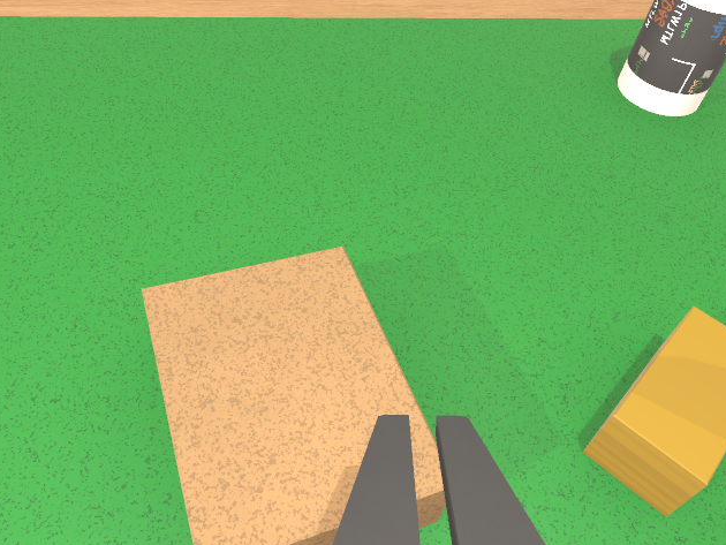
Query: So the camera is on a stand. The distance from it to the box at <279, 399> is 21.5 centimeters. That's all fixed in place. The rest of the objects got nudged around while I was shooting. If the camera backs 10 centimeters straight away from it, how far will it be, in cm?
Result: 31.5
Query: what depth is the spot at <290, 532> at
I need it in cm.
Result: 18.7
